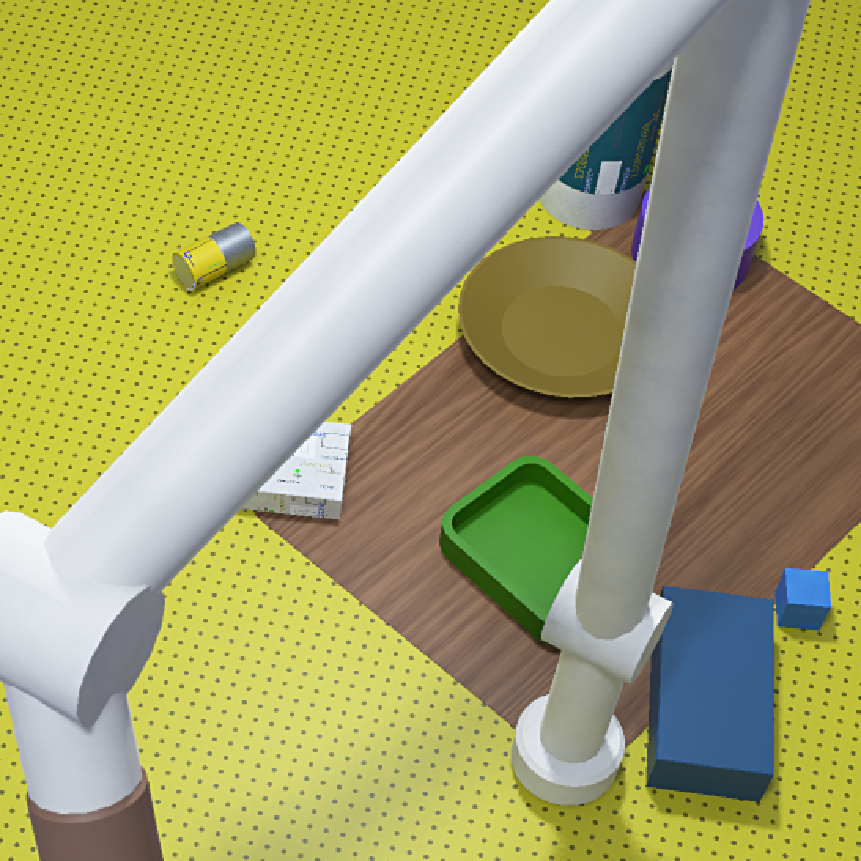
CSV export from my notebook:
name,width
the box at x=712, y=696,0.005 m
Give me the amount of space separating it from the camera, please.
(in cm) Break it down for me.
0.005 m can't be right, so I'll go by the picture.
Physical size ≈ 8.3 cm
Edges: (651, 691), (772, 696)
Size in pixels = √((772 - 651)² + (696 - 691)²) = 121 px
Focal length ≈ 1920 px
Depth = focal length · physical size / size in pixels = 1920 · 8.3 / 121 = 131.7 cm
